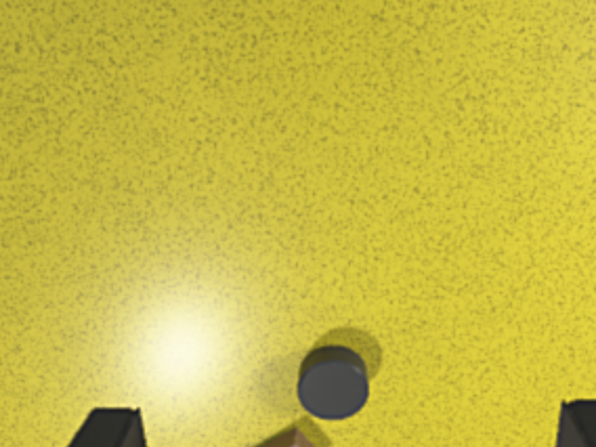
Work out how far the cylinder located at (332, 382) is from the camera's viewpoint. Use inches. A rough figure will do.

15 in

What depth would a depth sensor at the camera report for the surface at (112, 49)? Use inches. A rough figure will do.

14 in

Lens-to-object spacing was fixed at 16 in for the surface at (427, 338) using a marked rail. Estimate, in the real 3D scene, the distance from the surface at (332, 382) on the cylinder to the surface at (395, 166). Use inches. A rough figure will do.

5 in

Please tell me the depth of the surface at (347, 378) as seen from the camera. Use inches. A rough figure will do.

16 in

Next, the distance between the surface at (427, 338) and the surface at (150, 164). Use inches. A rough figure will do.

8 in

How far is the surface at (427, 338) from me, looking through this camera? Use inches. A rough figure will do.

16 in

